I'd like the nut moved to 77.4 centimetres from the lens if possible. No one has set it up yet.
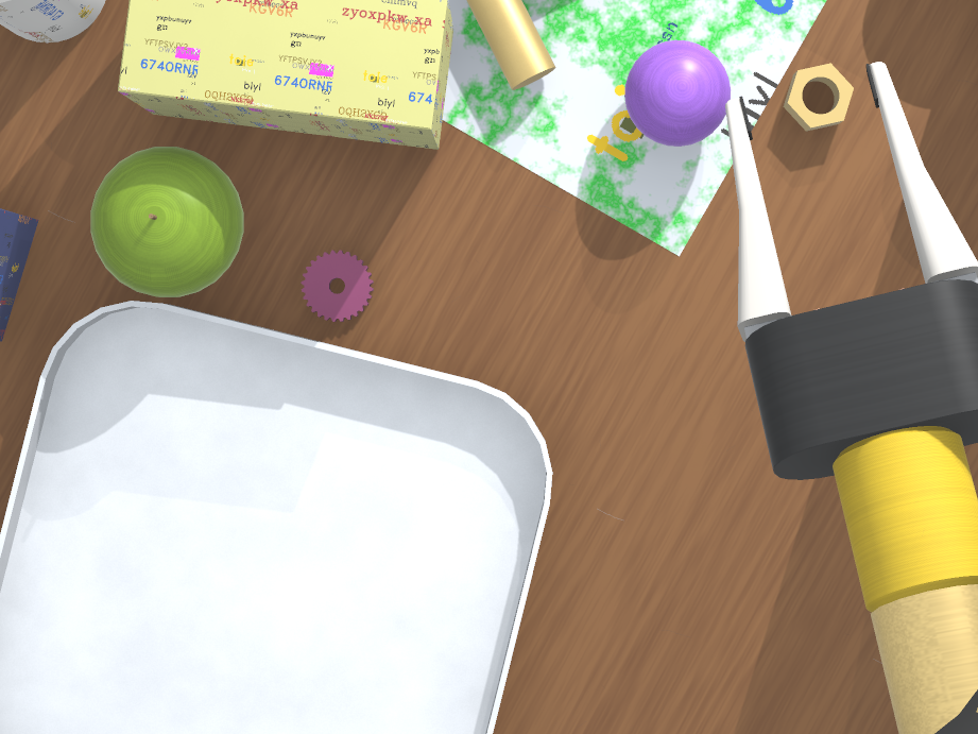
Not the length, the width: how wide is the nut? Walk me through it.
Distance ≈ 105.0 cm
Edges: (795, 118), (842, 75)
Apparent size = √((842 - 795)² + (118 - 75)²) = 64 px
Focal length ≈ 1930 px
Actual size = distance × apparent size / focal length = 105.0 × 64 / 1930 = 3.5 cm
